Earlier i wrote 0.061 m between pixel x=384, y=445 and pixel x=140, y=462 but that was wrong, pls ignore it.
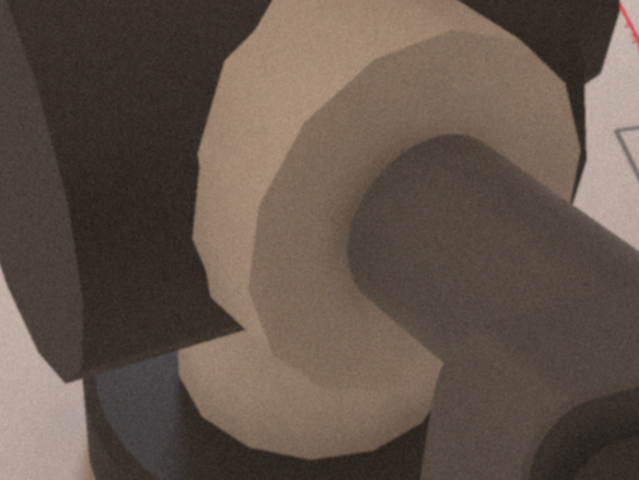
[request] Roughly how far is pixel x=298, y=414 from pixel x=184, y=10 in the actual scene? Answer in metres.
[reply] around 0.211 m
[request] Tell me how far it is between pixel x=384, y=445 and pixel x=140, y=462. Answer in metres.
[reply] around 0.072 m
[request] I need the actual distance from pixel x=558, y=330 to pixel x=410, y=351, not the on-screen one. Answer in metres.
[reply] around 0.115 m
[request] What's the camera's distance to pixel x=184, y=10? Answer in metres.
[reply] around 0.452 m
